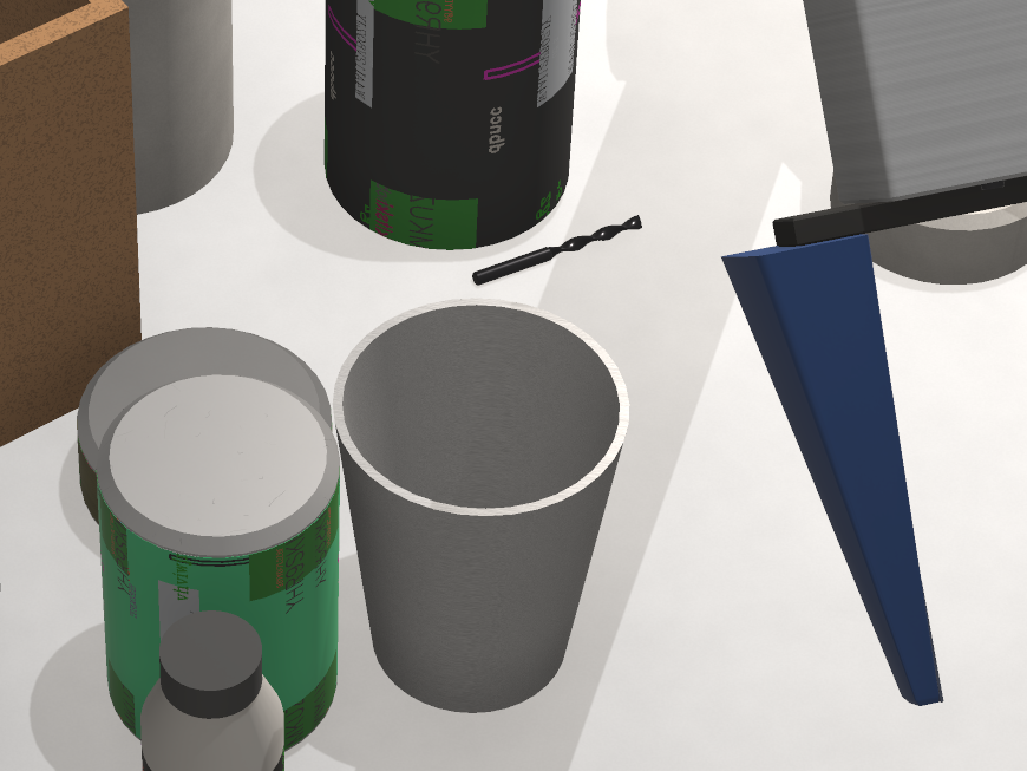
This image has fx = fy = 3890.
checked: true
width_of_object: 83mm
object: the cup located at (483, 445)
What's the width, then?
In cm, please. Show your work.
Real size = 8.3 cm (as stated)
No estimate is needed, so the answer is 8.3 cm.
